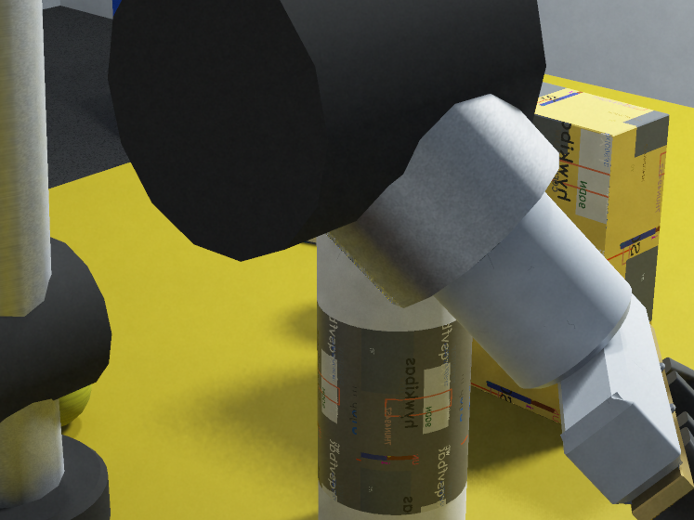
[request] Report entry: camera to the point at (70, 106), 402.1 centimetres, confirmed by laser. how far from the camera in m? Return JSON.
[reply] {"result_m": 4.021}
